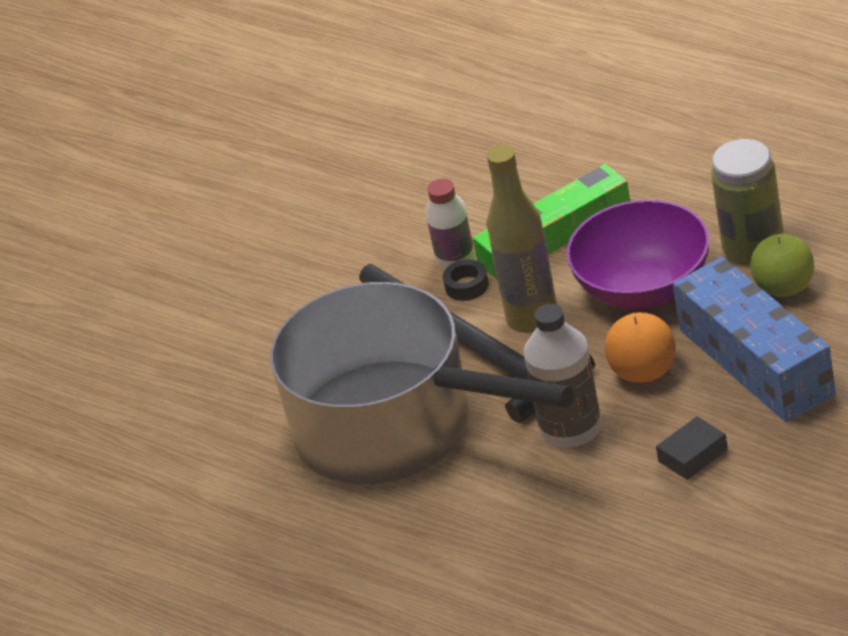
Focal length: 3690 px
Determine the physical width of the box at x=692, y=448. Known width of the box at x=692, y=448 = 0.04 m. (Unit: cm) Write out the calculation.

True size ~ 4.0 cm (your figure)
There's nothing to calculate: the width is 4.0 cm.
